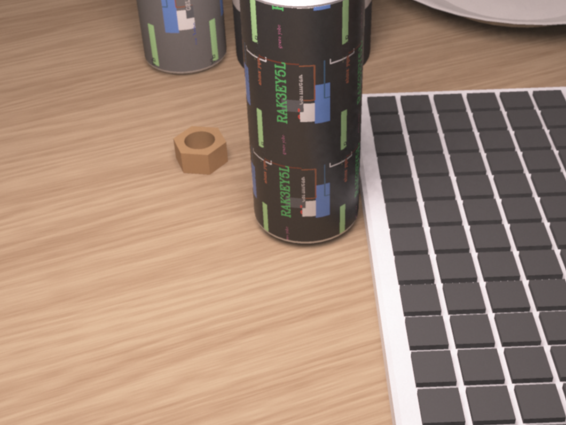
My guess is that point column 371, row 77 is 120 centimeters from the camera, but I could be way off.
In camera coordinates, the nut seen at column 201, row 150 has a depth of 47.2 centimeters.
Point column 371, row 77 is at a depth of 54.8 centimeters.
